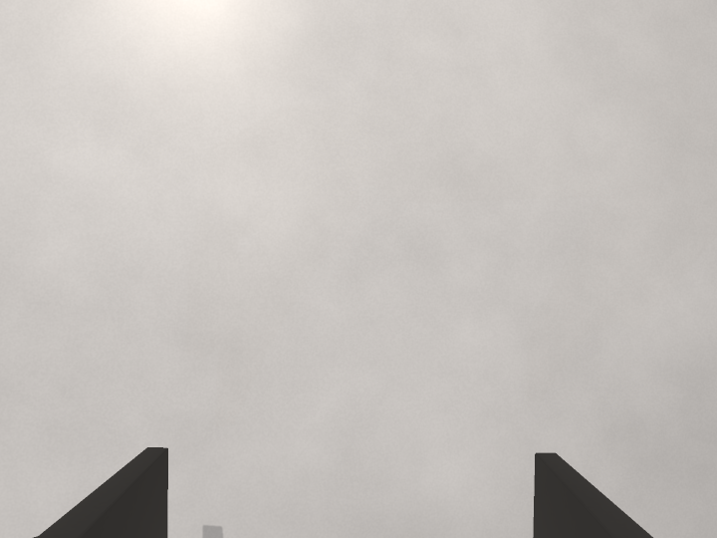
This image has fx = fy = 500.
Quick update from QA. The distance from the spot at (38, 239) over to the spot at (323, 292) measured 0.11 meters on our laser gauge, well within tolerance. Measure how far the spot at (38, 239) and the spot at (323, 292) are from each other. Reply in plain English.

Straight-line distance, the spot at (38, 239) to the spot at (323, 292): 0.11 meters.

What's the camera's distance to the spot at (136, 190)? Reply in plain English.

The camera sees the spot at (136, 190) at a depth of 0.196 meters.

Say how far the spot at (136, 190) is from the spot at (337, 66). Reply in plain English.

A string stretched from the spot at (136, 190) to the spot at (337, 66) would measure 0.095 meters.

